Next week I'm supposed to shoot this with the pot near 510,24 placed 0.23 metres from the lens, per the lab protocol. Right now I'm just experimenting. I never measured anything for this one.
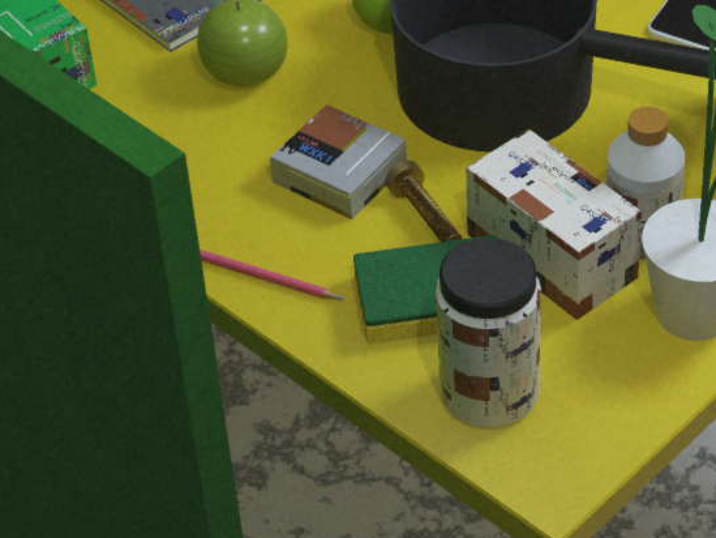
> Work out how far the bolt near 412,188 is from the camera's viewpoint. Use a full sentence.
In camera coordinates, the bolt near 412,188 has a depth of 1.67 metres.
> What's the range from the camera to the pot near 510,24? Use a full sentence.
The depth of the pot near 510,24 is 1.83 metres.
